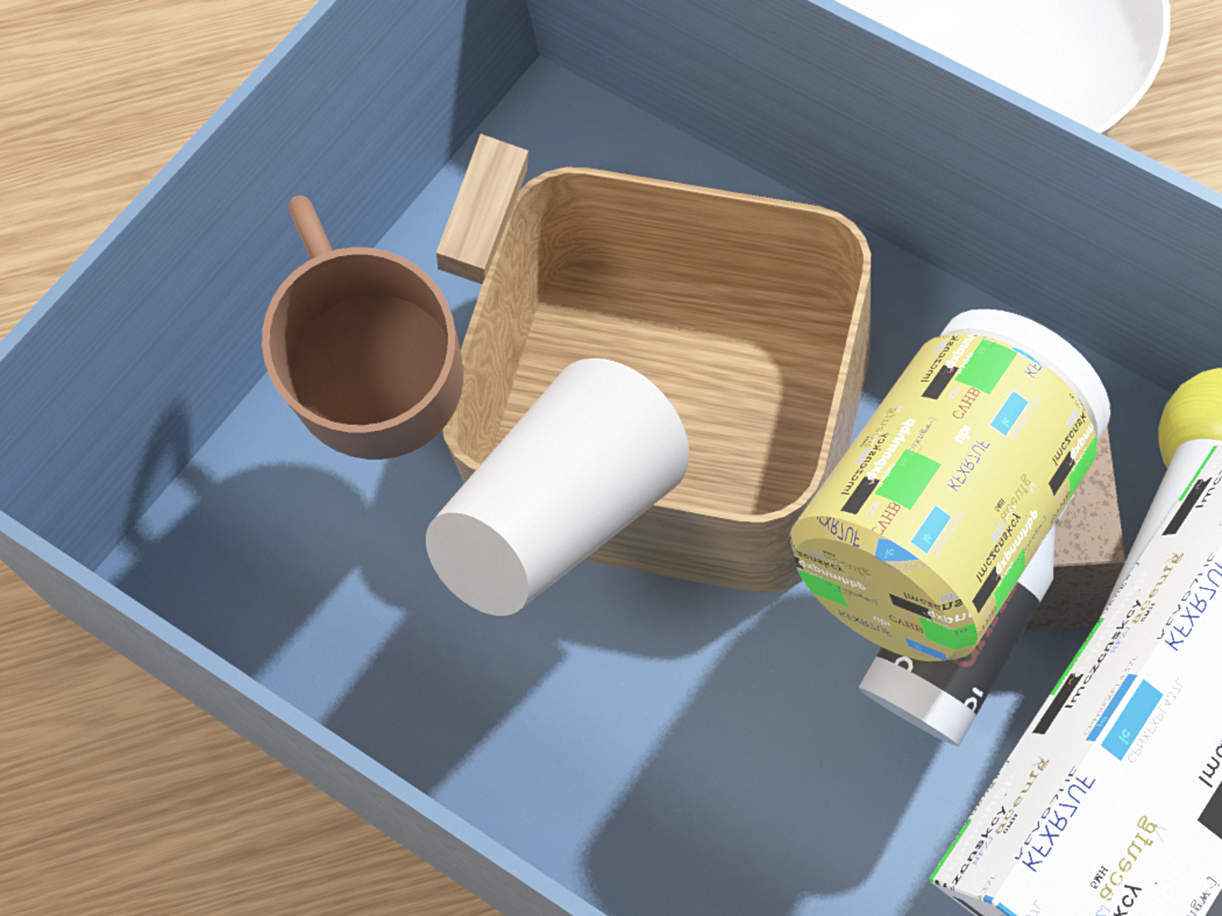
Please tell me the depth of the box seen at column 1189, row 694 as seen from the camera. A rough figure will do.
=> 27 inches
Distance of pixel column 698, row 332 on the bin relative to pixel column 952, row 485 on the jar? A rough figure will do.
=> 12 inches
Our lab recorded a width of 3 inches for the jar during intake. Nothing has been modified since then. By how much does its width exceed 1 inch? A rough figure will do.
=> 2 inches
